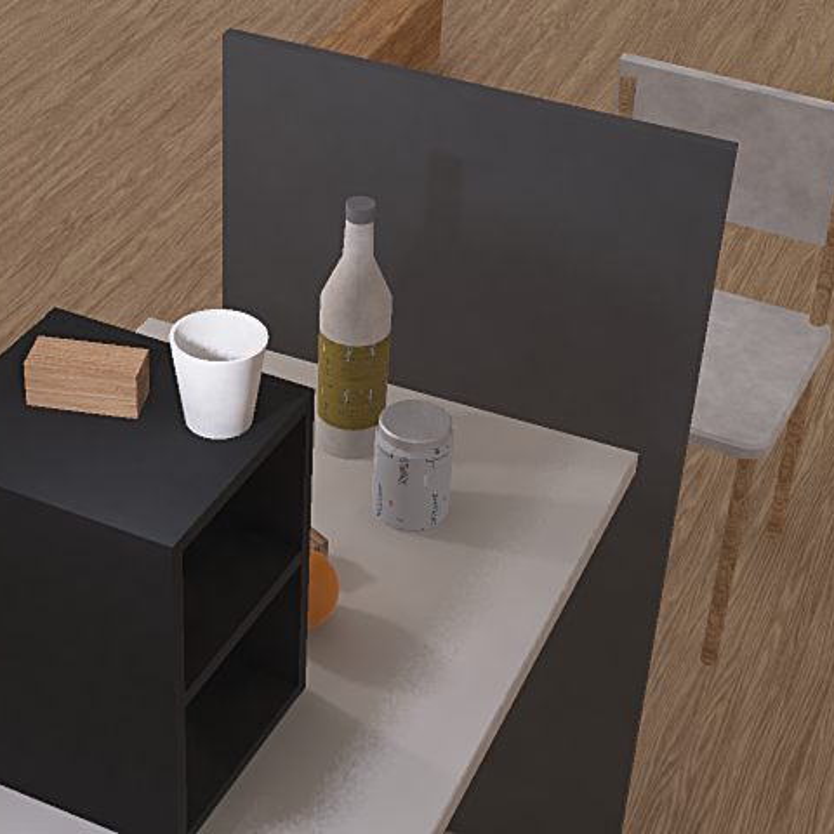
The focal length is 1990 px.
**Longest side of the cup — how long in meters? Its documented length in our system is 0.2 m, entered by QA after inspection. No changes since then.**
0.2 m

